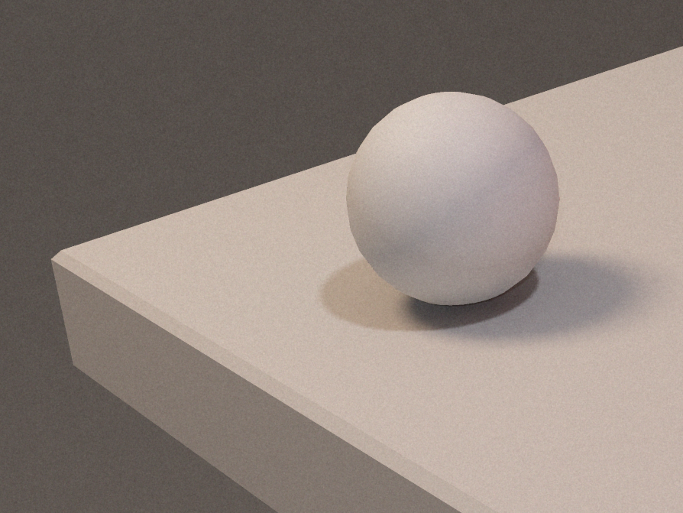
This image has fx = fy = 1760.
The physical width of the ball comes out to 39 mm.
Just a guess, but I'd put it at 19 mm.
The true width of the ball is 39 mm.
